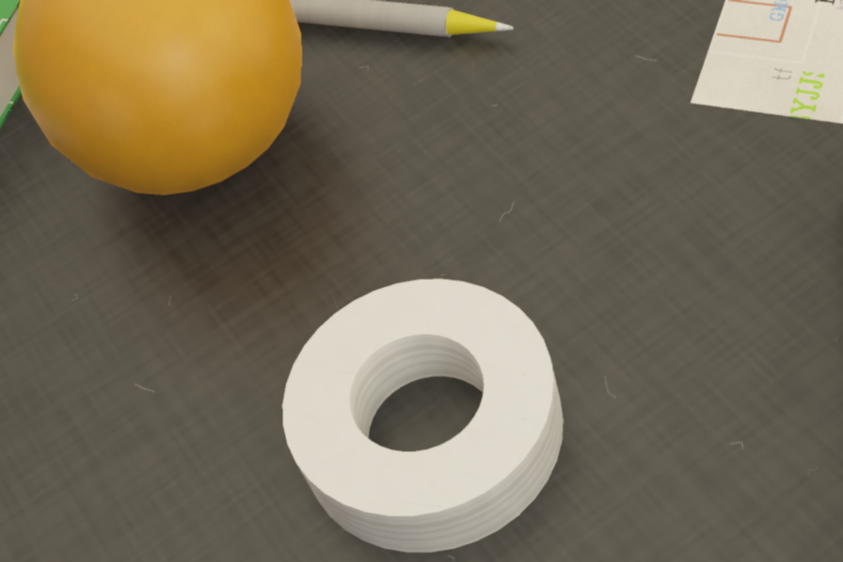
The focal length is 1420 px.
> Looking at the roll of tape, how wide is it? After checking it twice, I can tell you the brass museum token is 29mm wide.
62mm.
